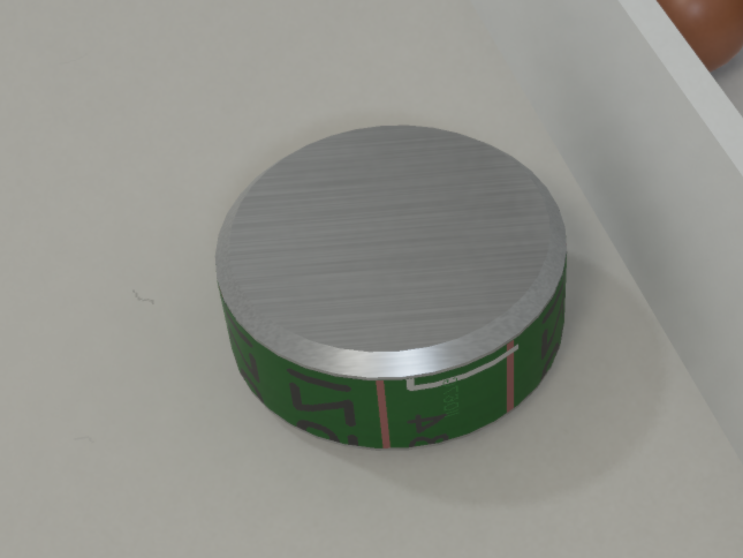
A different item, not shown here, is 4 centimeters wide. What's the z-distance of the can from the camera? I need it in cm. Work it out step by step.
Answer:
True size: about 8.1 cm
Endpoints: (219, 288), (565, 288)
Apparent size = 565 - 219 = 346 px
Focal length: about 1460 px
Depth = focal length * true size / apparent size = 1460 * 8.1 / 346 = 34.2 cm
